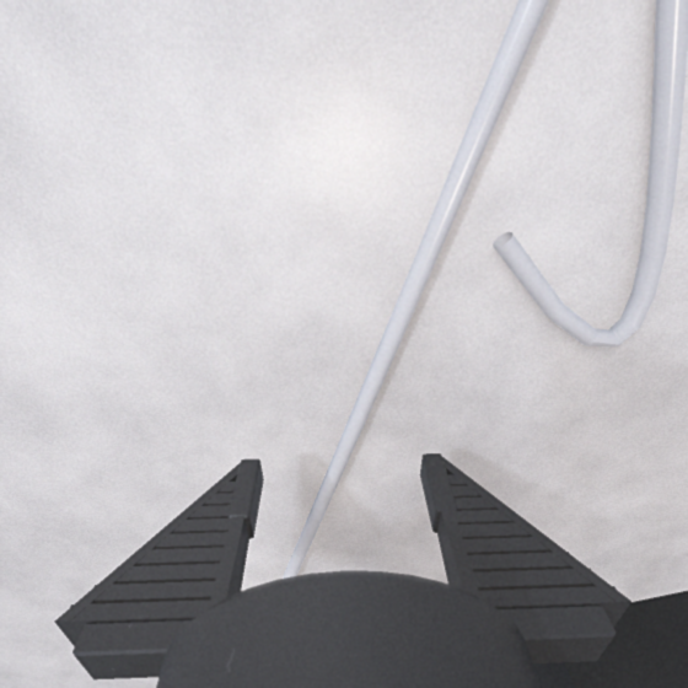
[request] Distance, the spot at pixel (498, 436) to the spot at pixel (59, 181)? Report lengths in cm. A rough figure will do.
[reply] 16 centimeters
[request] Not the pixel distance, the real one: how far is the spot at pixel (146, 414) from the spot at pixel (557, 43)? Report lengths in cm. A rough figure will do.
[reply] 16 centimeters
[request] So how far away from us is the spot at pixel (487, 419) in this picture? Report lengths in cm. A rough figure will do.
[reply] 15 centimeters
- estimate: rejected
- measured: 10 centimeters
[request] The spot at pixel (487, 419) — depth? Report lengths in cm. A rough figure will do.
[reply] 10 centimeters
